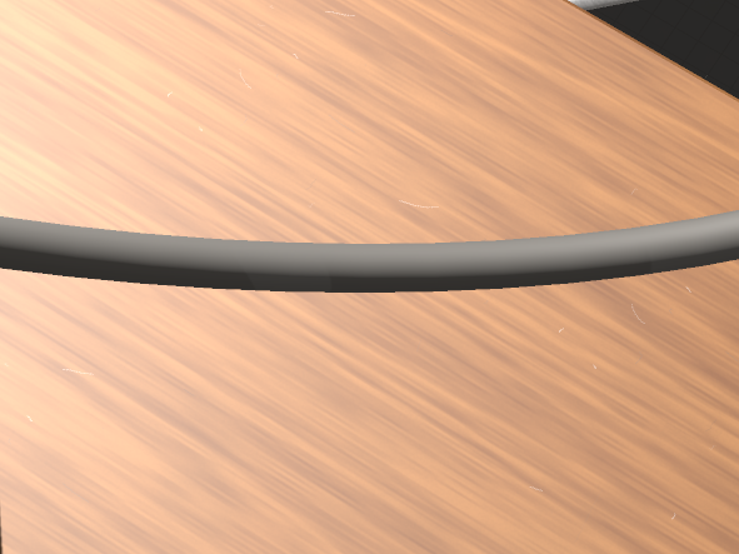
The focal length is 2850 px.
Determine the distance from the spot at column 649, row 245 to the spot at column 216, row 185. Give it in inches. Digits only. 11.5
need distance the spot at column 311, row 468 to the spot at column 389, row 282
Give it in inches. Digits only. 9.5
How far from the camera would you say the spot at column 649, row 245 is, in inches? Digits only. 27.7
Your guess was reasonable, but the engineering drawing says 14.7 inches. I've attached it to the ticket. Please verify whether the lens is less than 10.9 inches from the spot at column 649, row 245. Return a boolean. false
